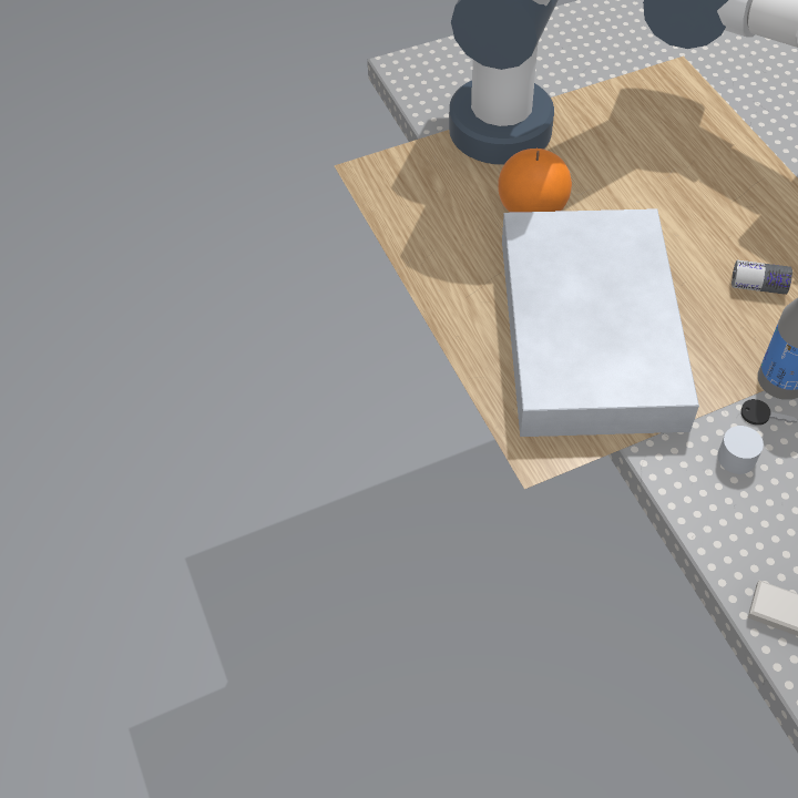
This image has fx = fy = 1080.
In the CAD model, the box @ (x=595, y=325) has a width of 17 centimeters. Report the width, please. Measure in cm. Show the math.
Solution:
Physical size = 17.0 cm (your figure)
So the width is 17.0 cm.
